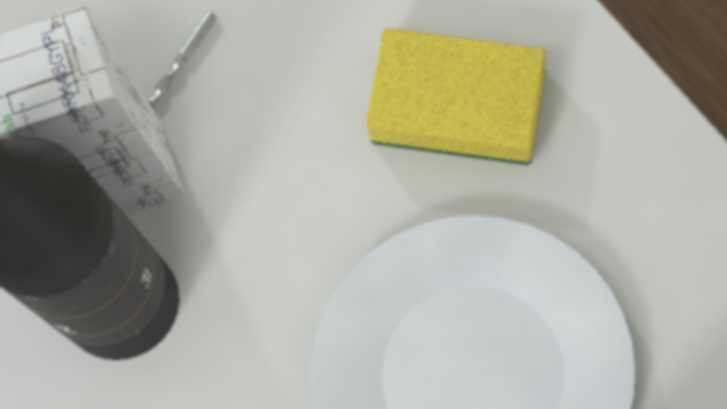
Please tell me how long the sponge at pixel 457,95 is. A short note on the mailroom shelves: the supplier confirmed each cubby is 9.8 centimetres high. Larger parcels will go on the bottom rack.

10.6 centimetres.

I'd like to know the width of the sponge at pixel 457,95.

7.3 centimetres.

